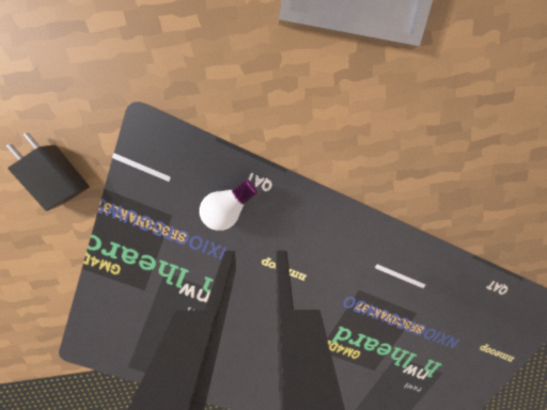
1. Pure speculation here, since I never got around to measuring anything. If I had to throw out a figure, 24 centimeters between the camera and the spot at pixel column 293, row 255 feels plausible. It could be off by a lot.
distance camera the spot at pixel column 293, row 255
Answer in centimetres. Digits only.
26.9
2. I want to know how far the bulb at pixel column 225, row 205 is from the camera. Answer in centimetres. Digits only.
21.9
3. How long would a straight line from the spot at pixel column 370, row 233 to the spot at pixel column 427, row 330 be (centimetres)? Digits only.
15
